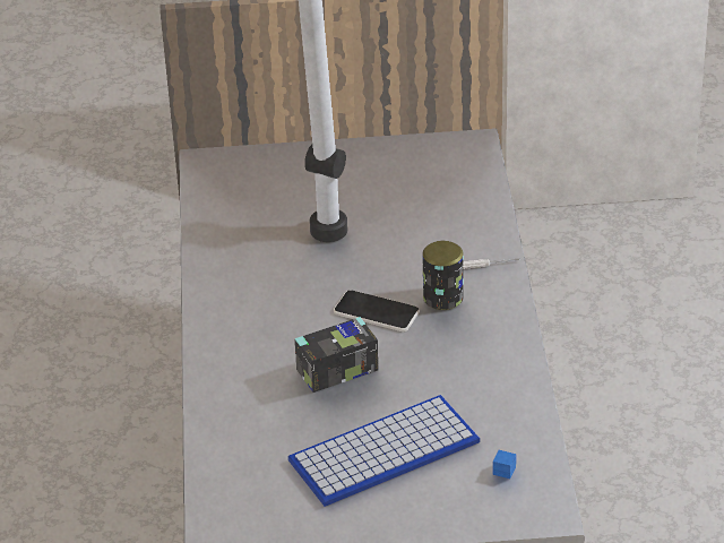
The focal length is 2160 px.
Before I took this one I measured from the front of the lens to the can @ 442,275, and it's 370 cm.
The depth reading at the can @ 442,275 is 370 cm.
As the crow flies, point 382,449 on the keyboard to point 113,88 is 224 cm.
